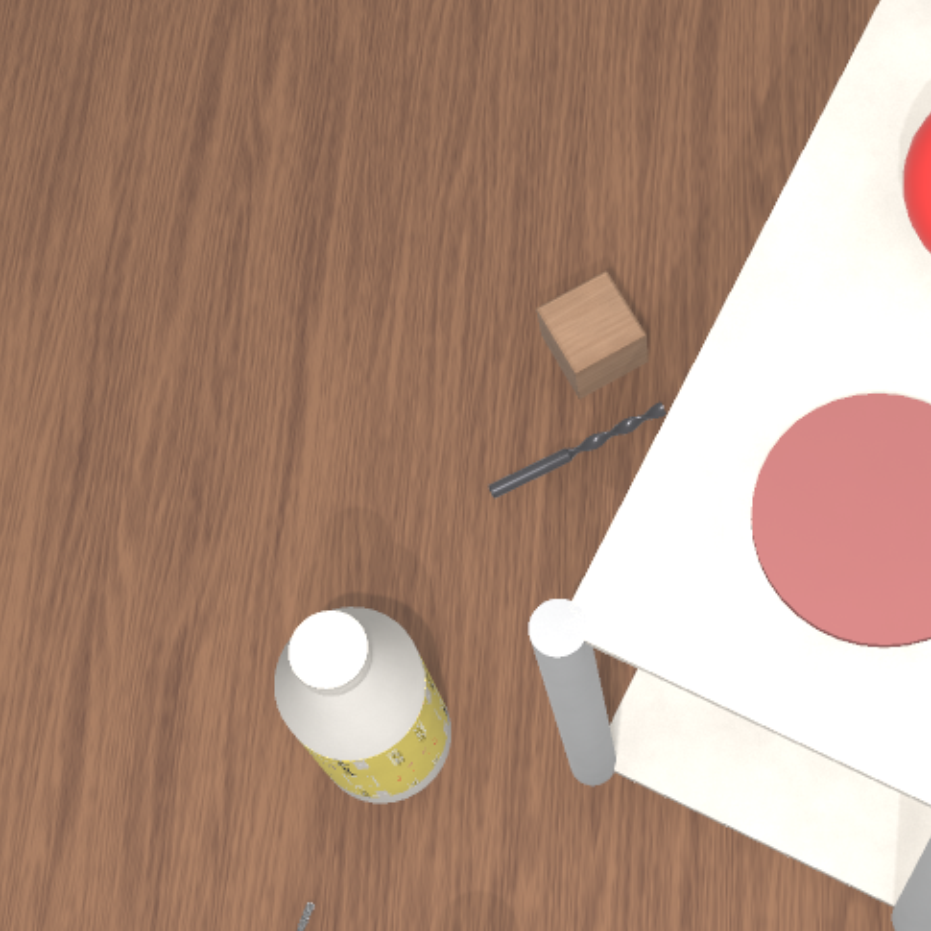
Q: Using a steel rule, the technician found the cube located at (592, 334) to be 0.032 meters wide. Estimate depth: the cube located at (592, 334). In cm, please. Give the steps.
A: True size = 3.2 cm (as stated)
Endpoints: (553, 356), (632, 313)
Size in pixels = √((632 − 553)² + (356 − 313)²) = 90 px
Focal length ≈ 2240 px
Distance = focal length × true size / size in pixels = 2240 × 3.2 / 90 = 79.6 cm
